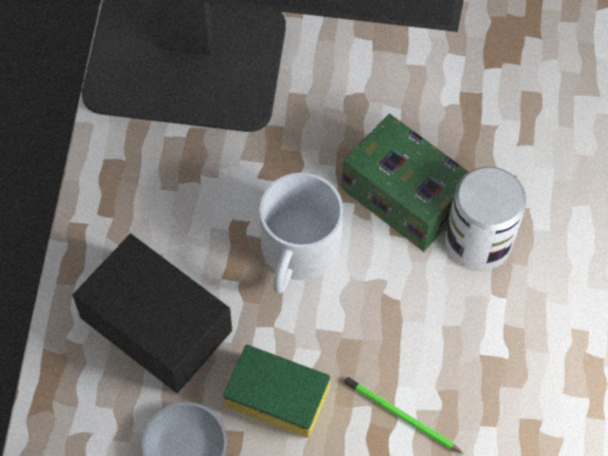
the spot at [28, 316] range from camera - 7.3 ft.
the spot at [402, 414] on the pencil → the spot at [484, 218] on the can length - 0.7 ft.
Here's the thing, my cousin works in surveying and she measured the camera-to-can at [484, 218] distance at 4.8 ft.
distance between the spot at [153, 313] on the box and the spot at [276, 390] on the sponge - 0.5 ft.
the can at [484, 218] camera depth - 4.8 ft.
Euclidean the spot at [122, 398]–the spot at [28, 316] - 2.5 ft.
